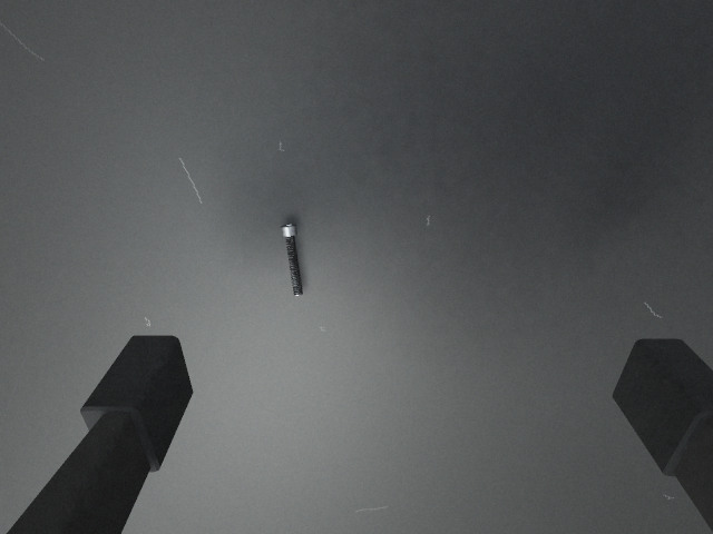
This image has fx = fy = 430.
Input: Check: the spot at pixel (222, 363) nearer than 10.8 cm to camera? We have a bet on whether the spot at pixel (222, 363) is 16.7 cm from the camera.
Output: no
